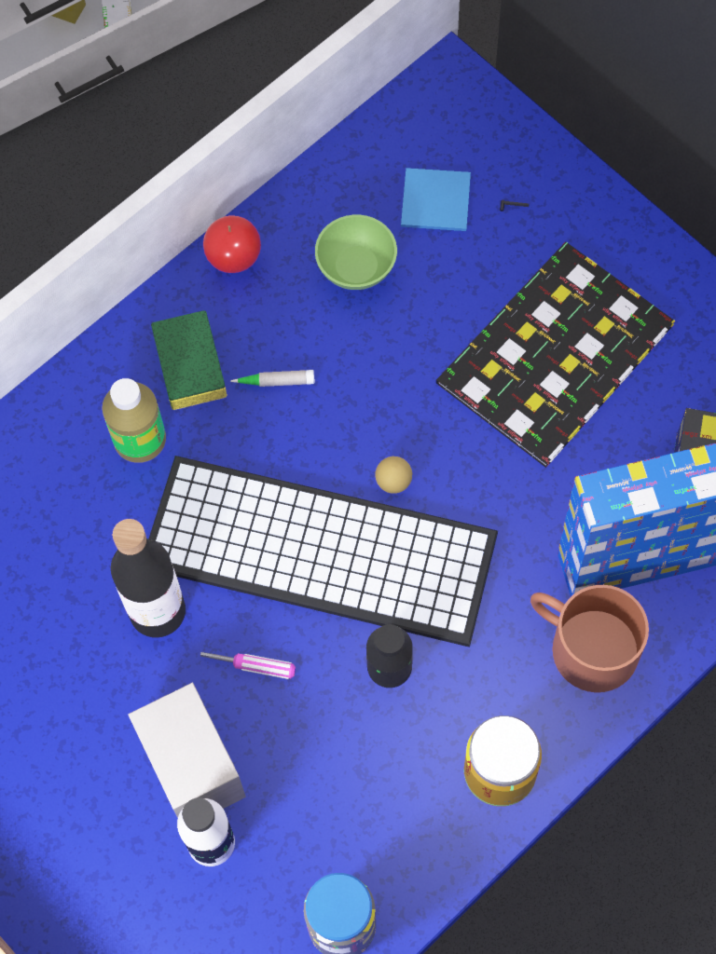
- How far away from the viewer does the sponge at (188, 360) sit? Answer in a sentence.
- The range from the camera to the sponge at (188, 360) is 206 cm.
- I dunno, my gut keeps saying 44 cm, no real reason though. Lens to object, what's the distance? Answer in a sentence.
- In camera coordinates, the sponge at (188, 360) has a depth of 206 cm.
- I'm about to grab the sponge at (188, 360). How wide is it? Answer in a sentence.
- The width across the sponge at (188, 360) works out to 6 cm.
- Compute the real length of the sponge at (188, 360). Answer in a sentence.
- The span of the sponge at (188, 360) along its longest direction is 10 cm.
